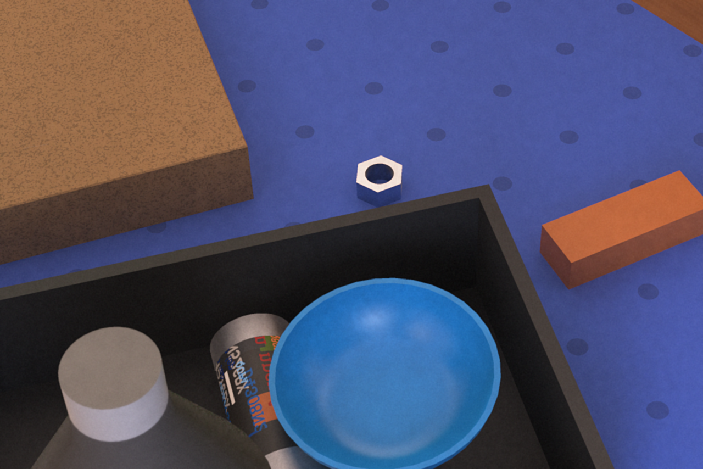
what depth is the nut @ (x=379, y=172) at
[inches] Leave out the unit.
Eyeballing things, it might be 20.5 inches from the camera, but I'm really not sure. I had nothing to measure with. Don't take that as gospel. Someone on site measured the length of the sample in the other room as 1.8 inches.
36.8

